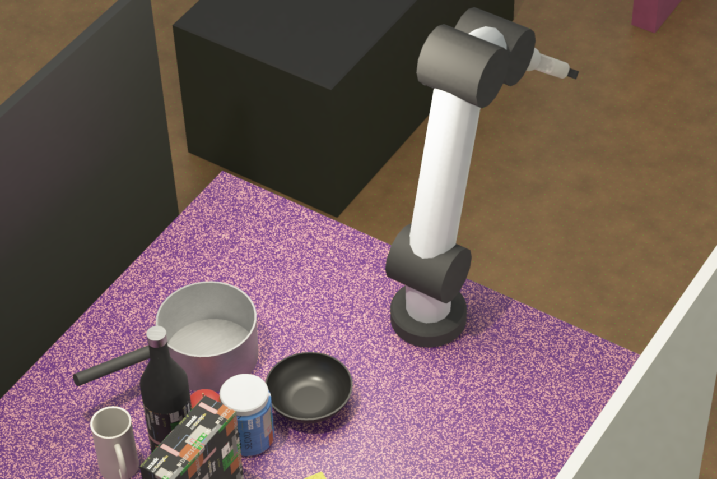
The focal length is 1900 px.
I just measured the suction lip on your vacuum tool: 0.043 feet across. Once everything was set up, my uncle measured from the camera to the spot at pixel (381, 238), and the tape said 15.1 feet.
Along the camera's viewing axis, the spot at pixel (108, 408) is 10 feet out.
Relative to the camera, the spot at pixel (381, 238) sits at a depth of 15.1 feet.
